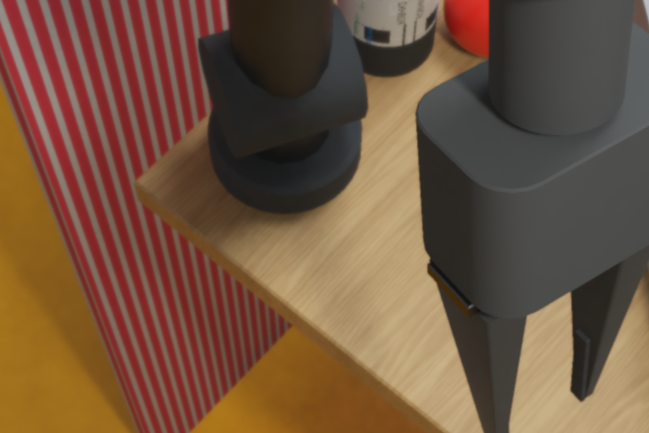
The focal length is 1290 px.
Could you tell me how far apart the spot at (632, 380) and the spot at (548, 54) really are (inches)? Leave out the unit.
21.5
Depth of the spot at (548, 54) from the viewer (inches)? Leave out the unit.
14.1
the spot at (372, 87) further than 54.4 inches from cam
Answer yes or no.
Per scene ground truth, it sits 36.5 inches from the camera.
no
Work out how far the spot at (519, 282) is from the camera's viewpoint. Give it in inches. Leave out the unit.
15.1
